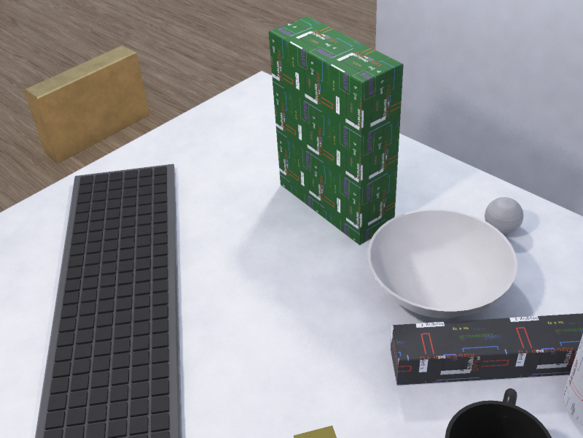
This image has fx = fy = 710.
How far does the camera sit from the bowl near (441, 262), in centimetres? Estimated at 79 cm.
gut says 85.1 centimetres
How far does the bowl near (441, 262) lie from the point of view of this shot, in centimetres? Roughly 79 cm.
